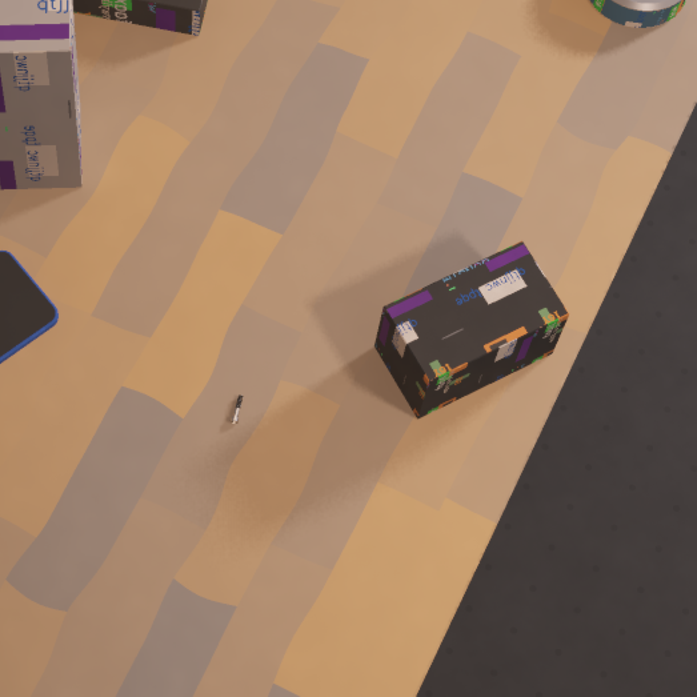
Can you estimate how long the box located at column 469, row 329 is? 0.4 ft.
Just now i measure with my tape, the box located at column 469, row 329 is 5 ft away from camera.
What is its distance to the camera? 5 ft.
